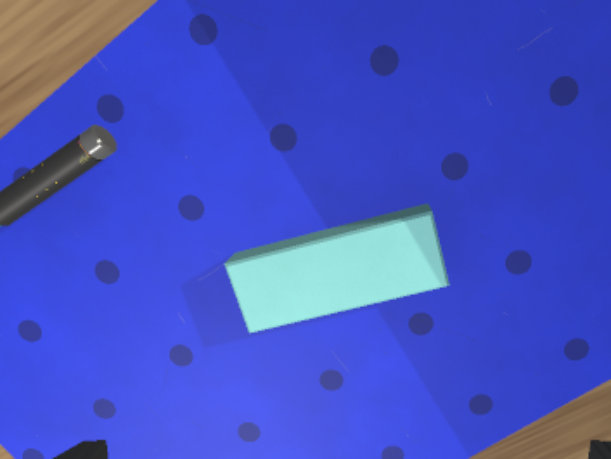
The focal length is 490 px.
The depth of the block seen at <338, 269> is 22 centimeters.
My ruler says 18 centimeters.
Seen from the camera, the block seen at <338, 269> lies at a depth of 18 centimeters.
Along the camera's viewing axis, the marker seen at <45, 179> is 19 centimeters out.
